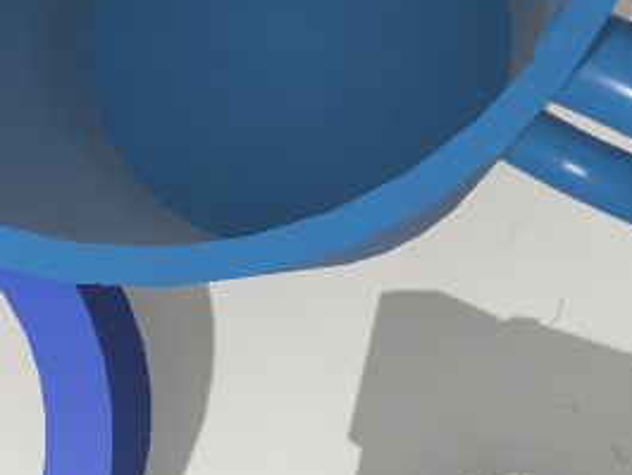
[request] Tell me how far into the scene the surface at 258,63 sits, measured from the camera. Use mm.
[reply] 187
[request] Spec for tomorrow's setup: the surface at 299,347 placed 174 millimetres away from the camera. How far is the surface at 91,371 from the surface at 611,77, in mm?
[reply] 102
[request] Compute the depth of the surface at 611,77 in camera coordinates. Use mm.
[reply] 93
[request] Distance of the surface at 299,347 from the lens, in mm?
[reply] 189
